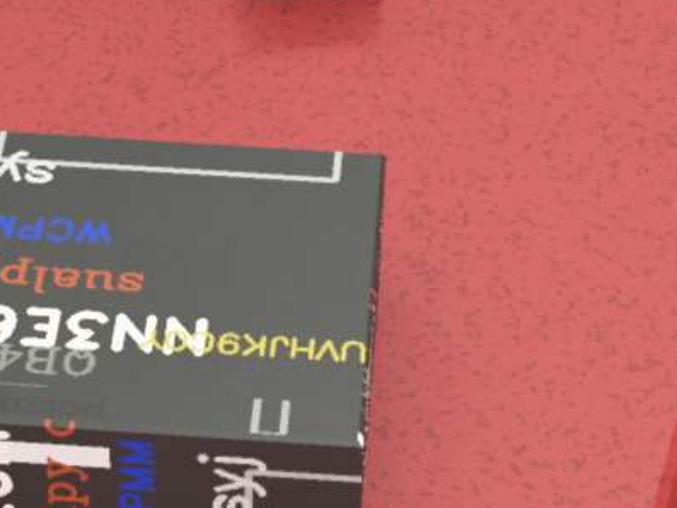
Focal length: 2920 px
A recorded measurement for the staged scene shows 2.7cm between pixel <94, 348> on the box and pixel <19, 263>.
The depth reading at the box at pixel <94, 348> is 51.2cm.
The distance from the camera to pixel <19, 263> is 52.9cm.
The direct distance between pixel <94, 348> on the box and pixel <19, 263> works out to 2.7cm.
